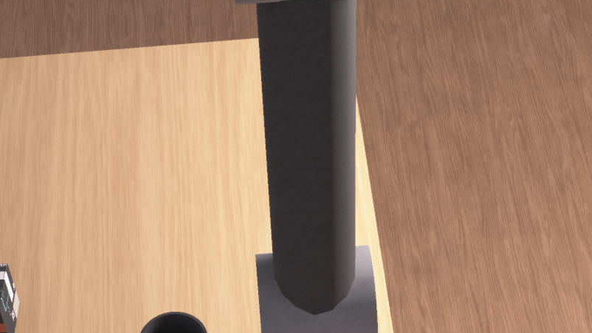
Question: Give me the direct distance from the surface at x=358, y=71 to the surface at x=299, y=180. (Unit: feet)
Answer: Close to 5.6 feet.

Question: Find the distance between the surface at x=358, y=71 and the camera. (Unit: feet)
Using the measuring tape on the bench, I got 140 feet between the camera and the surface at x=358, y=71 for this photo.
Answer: I think there's been a mix-up: it looks like 9.8 feet, not 140 feet.

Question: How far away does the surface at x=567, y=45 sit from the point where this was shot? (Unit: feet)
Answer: Somewhere near 9.9 feet.

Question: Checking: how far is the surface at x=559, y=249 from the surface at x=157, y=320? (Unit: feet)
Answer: approx 4.3 feet

